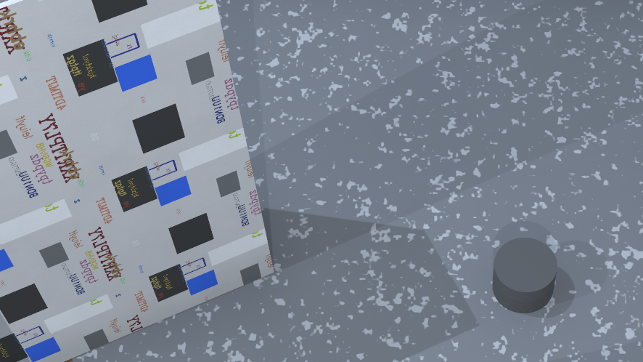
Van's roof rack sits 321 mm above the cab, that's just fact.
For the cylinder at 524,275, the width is 36 mm.
